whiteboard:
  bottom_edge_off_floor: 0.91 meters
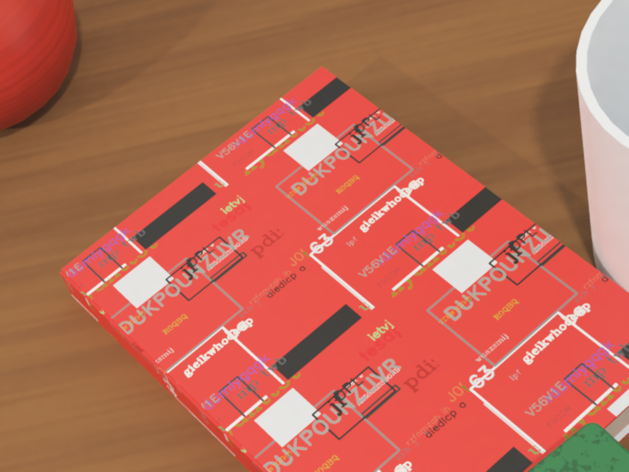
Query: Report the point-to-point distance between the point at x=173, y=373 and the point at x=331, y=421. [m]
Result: 0.057
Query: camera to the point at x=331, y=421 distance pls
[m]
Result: 0.515
